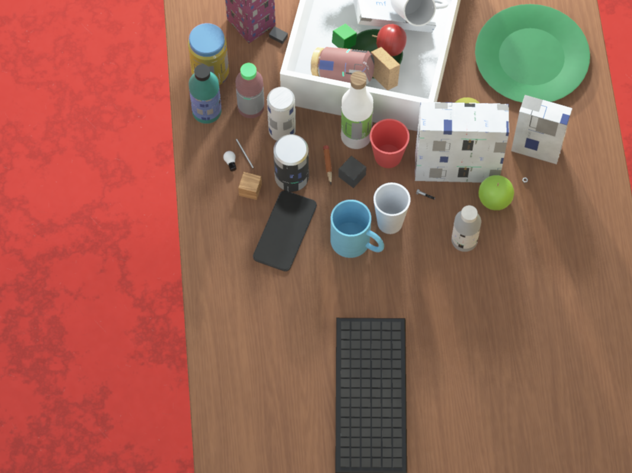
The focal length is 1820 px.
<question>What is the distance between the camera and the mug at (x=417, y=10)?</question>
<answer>11.9 ft</answer>
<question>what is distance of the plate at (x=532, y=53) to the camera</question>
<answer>12 ft</answer>
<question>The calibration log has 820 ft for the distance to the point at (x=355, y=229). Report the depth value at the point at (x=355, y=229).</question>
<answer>I think there's been a mix-up: it looks like 11.5 ft, not 820 ft.</answer>
